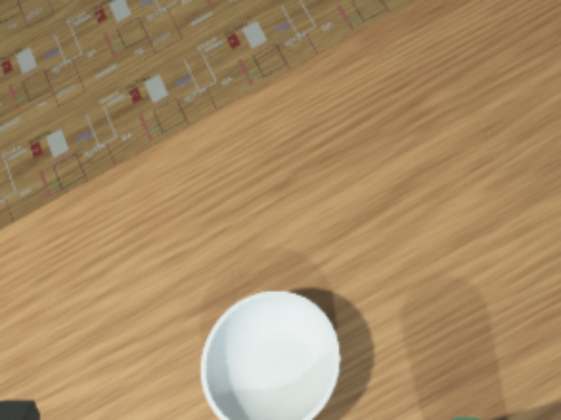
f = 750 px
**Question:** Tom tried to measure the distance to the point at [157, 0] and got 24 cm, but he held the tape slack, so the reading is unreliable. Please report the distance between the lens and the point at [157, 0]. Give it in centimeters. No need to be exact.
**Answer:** Depth: 145 cm.

